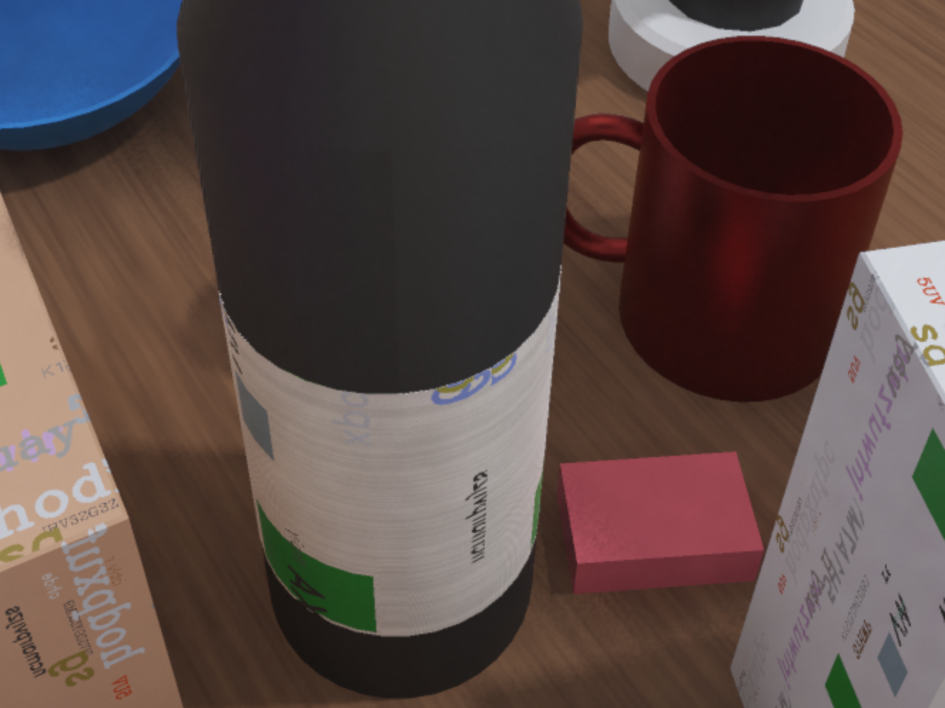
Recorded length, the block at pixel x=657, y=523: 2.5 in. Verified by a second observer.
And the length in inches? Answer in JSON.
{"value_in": 2.5}

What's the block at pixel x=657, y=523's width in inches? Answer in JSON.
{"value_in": 1.7}

